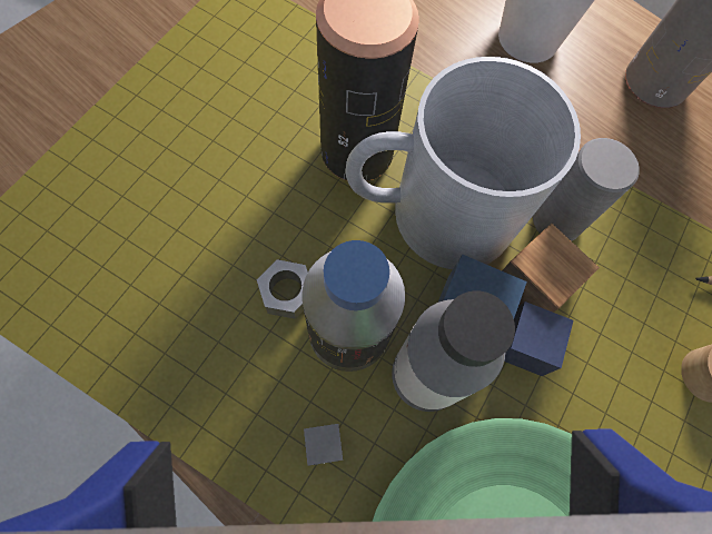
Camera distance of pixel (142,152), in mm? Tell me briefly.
The camera is 389 millimetres from pixel (142,152).
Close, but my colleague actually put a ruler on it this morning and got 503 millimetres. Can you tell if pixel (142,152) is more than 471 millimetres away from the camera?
Yep.
